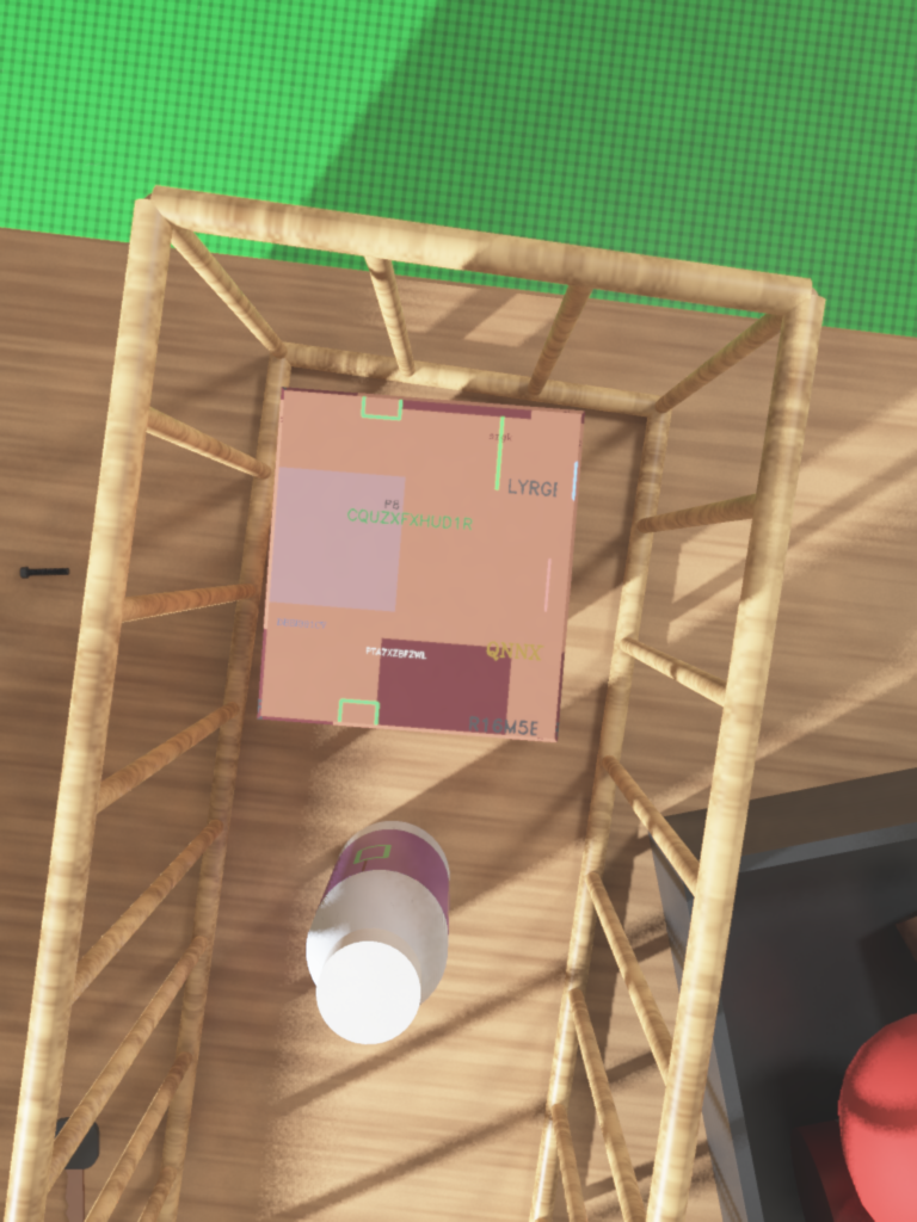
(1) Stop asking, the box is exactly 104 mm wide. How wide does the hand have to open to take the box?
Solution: 104 mm
